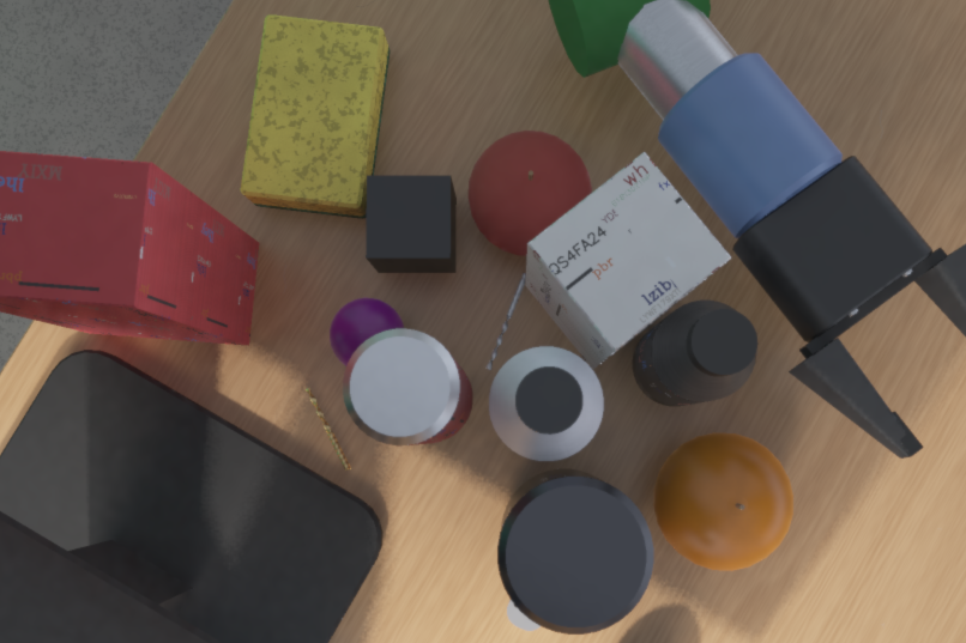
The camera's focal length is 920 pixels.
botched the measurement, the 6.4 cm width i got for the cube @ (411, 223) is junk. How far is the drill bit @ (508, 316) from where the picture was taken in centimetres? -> 54.5 cm
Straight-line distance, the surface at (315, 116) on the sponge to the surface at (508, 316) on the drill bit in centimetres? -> 16 cm
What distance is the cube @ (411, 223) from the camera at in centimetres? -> 50.5 cm
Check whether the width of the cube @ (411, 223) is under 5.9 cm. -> yes
